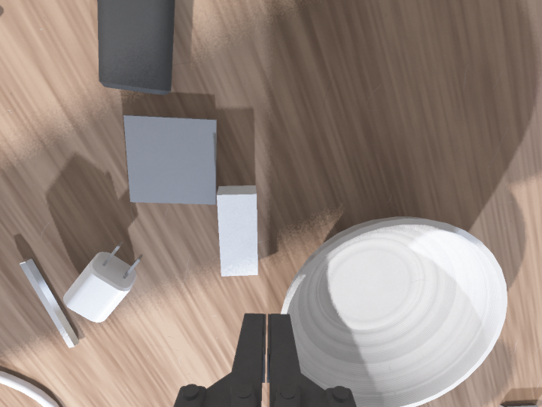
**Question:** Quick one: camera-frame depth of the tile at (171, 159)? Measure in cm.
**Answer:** 18.4 cm

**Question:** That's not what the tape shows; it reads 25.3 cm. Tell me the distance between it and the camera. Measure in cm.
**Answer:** 25.3 cm

